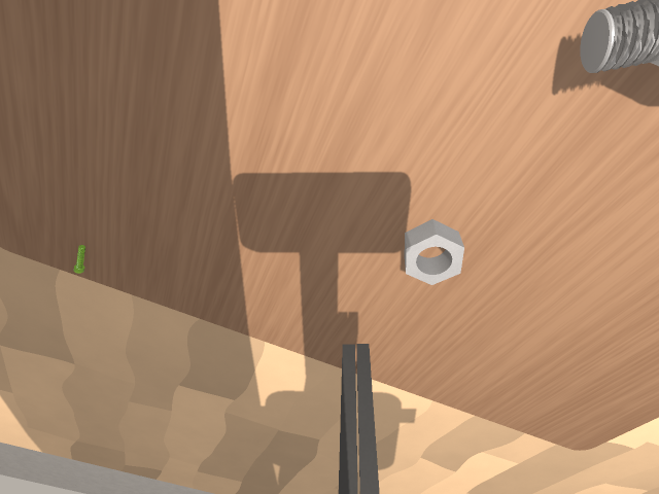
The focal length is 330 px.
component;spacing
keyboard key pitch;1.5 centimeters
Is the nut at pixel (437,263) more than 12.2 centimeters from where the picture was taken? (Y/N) Y
